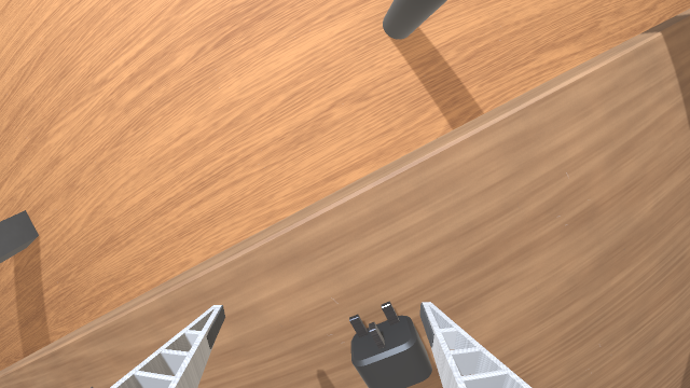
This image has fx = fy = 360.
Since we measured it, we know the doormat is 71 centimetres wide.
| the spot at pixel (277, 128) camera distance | 101.6 centimetres |
